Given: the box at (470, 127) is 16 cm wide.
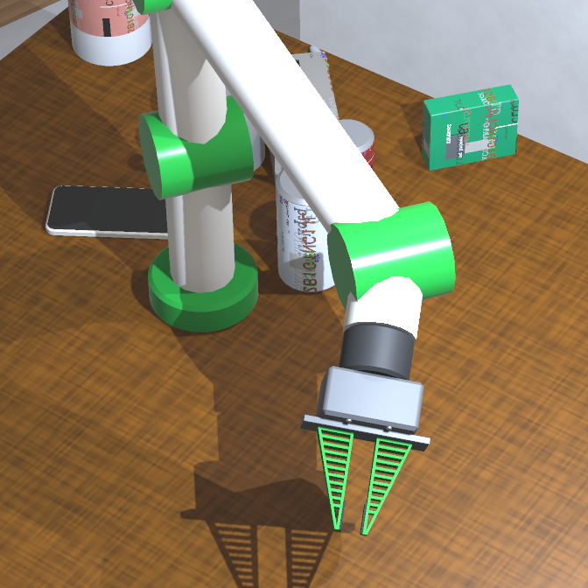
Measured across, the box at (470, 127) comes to 16 cm.
